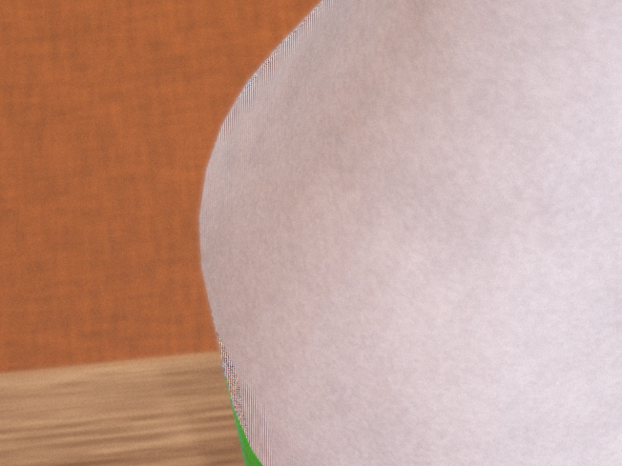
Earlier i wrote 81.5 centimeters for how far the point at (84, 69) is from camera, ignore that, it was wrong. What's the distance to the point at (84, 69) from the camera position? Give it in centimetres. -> 142.2 centimeters
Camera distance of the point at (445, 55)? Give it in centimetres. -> 11.7 centimeters
